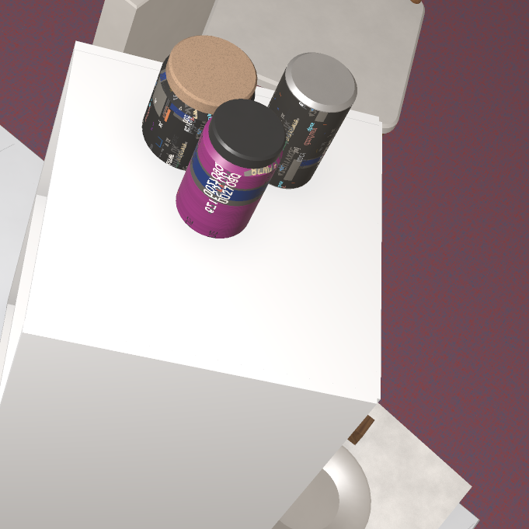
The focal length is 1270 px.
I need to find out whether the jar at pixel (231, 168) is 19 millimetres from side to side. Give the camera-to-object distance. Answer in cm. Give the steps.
Real size ≈ 6.8 cm
Edge pixels: (194, 150), (266, 186)
Size in the image = √((266 − 194)² + (186 − 150)²) = 80 px
Depth = focal length × real size ÷ size in the image = 1270 × 6.8 ÷ 80 = 108.0 cm
